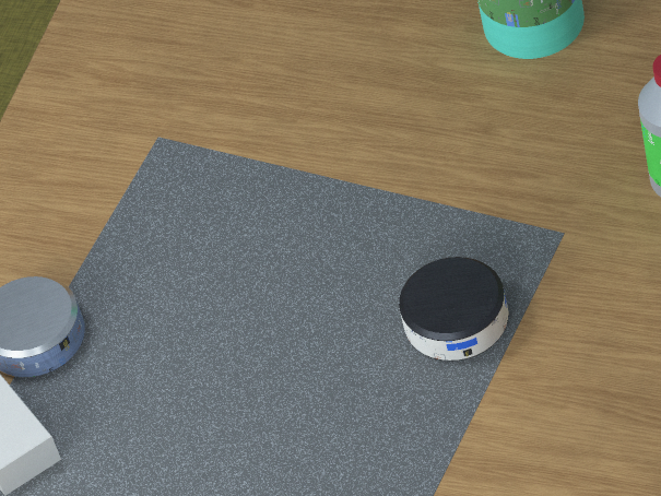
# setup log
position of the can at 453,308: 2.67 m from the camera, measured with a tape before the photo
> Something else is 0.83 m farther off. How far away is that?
3.5 m
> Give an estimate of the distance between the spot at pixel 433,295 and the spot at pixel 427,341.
0.04 m
